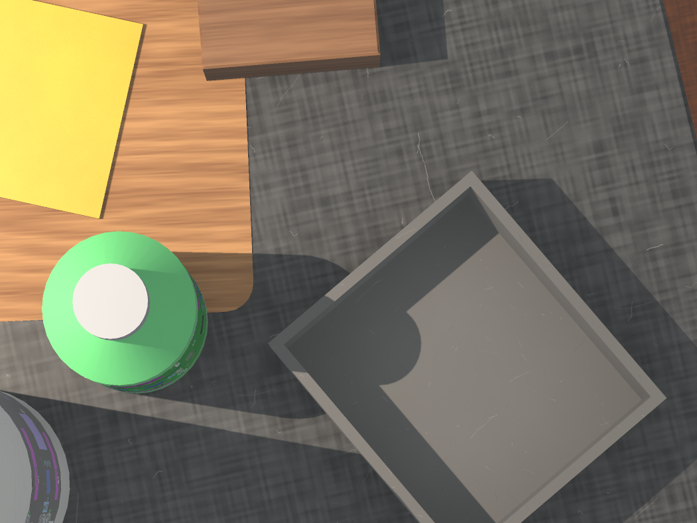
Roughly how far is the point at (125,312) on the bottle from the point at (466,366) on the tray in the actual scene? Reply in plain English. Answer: They're about 200 millimeters apart.
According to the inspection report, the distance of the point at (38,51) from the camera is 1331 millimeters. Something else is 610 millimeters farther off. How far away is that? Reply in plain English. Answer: It works out to 1941 millimeters.
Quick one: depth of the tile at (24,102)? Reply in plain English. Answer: Depth: 1329 millimeters.
